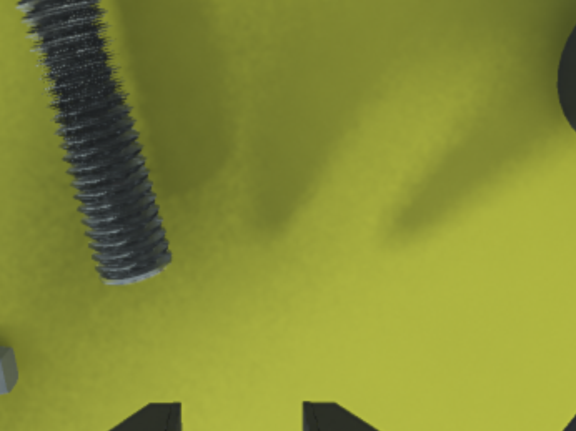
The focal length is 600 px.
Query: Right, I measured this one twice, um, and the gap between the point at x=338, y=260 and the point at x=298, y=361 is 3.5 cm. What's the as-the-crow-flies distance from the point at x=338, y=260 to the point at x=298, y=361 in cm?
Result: 3.5 cm
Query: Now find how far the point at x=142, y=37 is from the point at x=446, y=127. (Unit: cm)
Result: 8.4 cm
